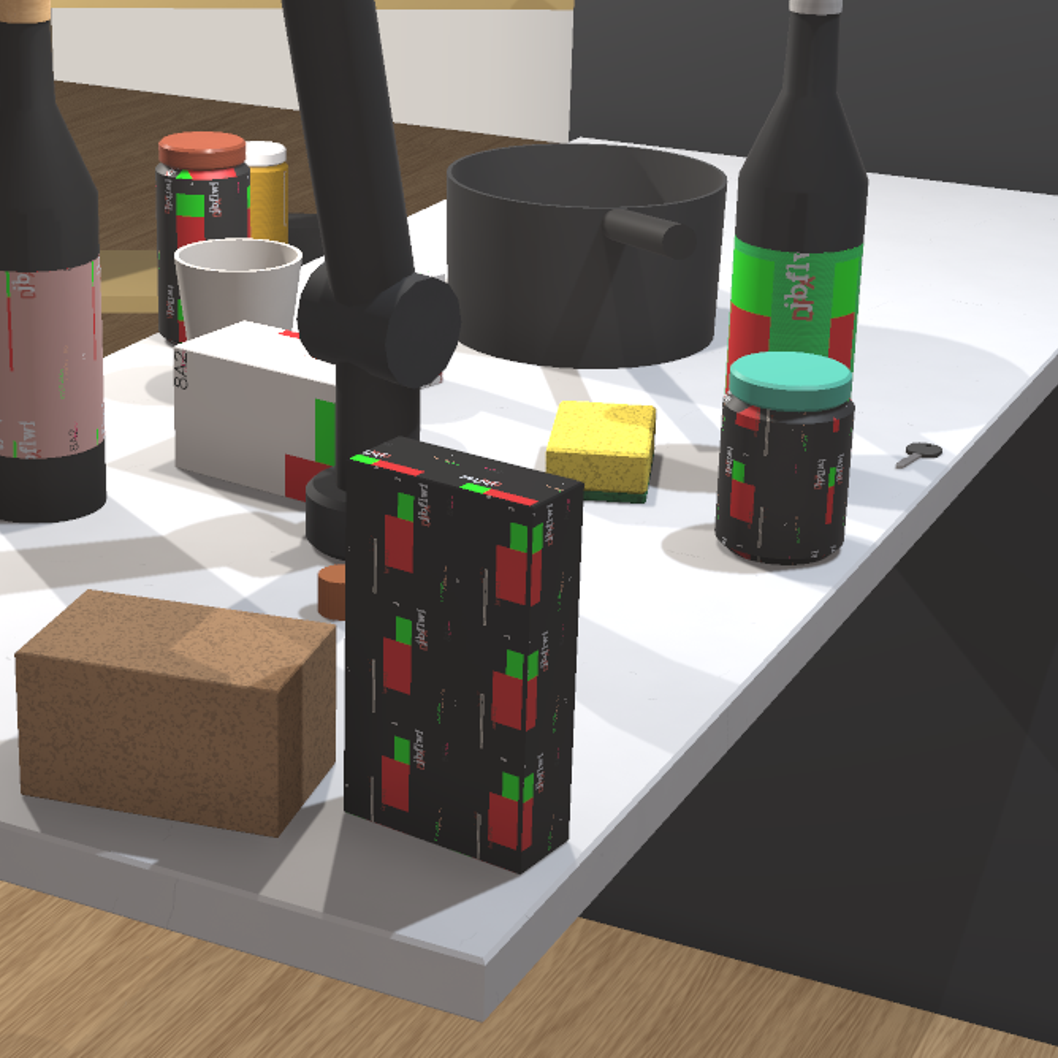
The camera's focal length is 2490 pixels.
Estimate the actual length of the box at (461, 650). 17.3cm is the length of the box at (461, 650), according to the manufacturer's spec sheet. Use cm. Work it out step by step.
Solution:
Actual size = 17.3 cm (your figure)
Answer: 17.3 cm
